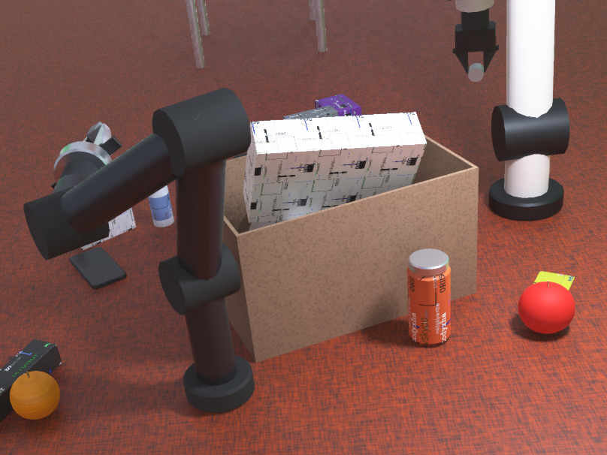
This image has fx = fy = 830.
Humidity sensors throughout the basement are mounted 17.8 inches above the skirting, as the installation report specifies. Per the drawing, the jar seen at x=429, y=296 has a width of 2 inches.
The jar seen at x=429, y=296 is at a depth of 40.1 inches.
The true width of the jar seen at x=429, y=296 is 2 inches.
